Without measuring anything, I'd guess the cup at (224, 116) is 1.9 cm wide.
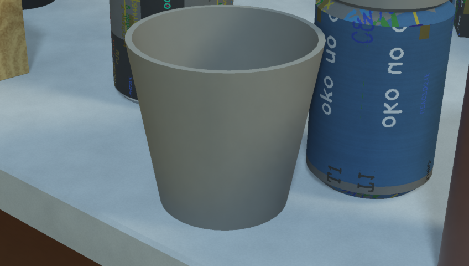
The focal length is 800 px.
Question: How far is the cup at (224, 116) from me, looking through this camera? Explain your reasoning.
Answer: Physical size ≈ 7.5 cm
Opposite edges: (137, 94), (302, 134)
Apparent size = √((302 - 137)² + (134 - 94)²) = 170 px
Distance = focal length × physical size / apparent size = 800 × 7.5 / 170 = 35.3 cm
